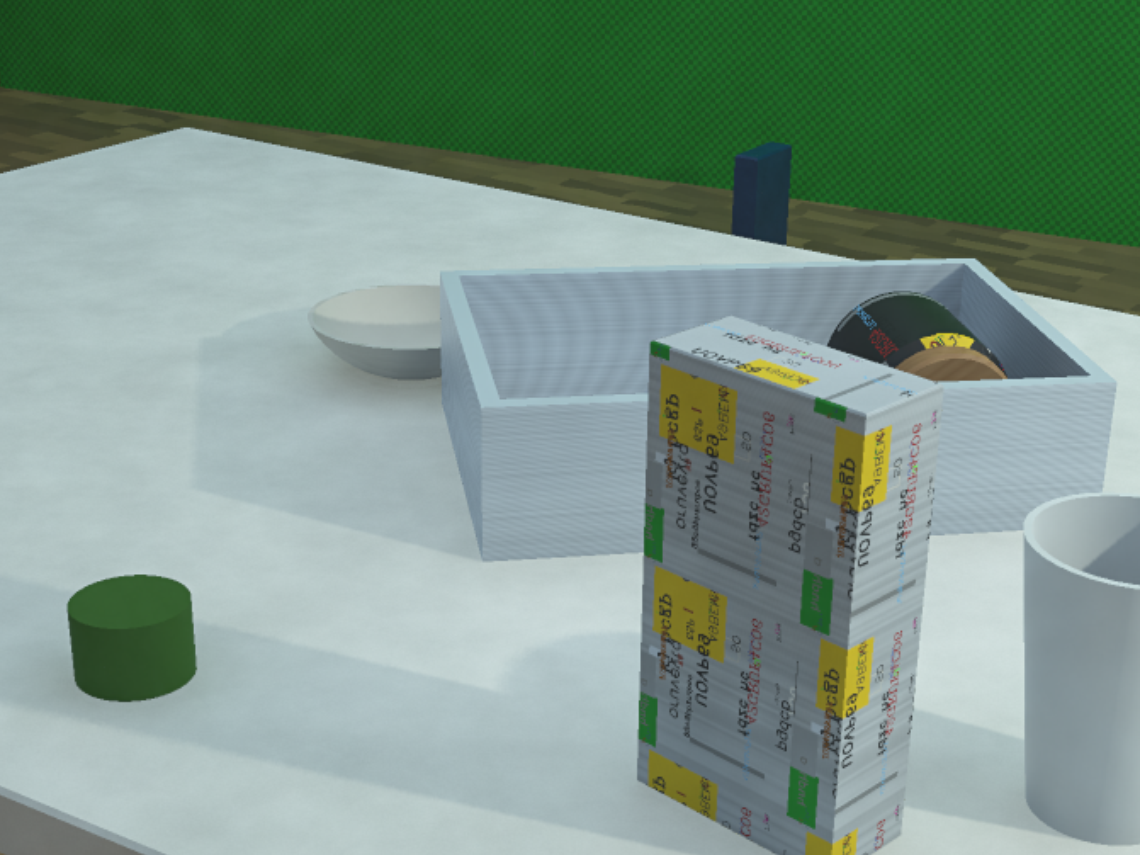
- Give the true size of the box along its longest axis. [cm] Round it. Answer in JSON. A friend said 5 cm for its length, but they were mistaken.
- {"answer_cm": 18}
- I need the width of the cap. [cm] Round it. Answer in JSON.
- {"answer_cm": 4}
